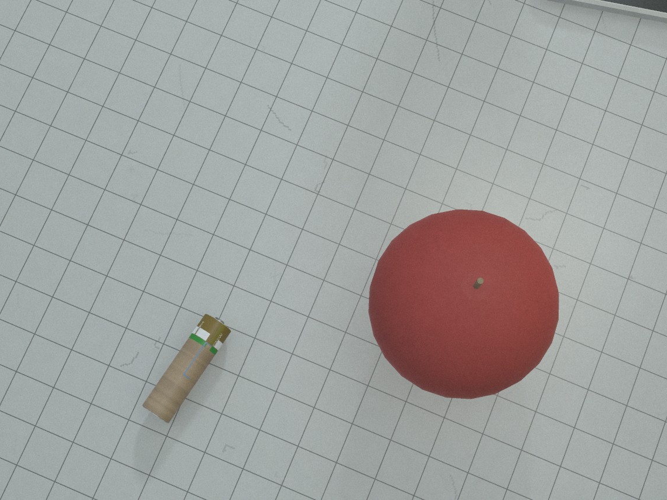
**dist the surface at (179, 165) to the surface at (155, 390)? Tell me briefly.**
It's about 10.9 centimeters.

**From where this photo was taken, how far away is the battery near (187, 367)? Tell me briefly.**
Looks like 49.5 centimeters.

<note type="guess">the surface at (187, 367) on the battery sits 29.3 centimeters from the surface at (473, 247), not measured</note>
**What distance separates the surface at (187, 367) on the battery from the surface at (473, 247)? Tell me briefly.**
Approximately 14 centimeters.

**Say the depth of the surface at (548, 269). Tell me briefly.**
Around 46.5 centimeters.

